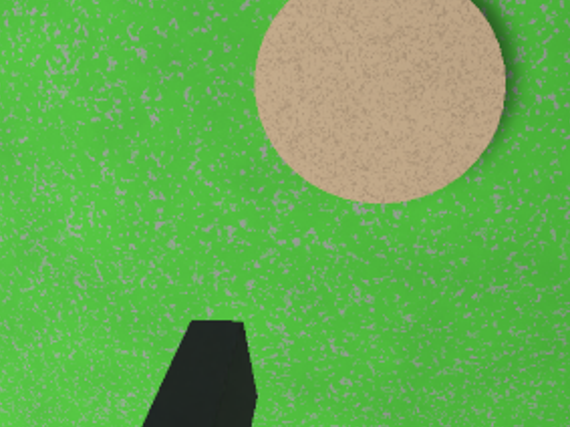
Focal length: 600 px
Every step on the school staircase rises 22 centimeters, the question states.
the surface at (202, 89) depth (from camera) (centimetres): 23.9
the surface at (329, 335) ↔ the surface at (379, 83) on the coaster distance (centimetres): 12.8
